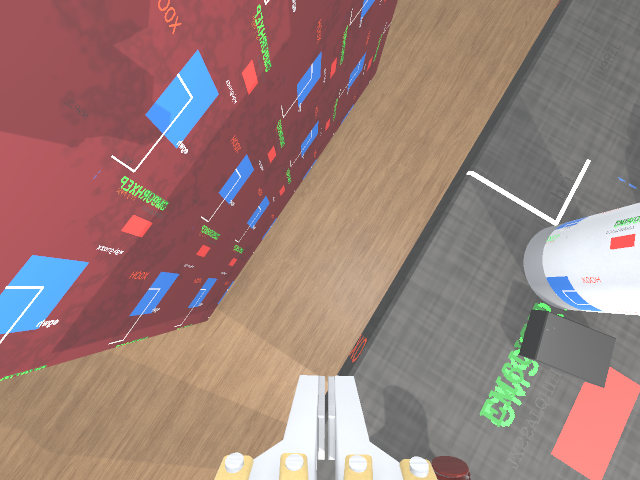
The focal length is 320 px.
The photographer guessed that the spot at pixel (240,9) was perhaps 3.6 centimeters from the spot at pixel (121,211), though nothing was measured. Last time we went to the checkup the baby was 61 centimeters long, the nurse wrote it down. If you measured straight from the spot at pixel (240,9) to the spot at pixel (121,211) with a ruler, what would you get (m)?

0.214 metres

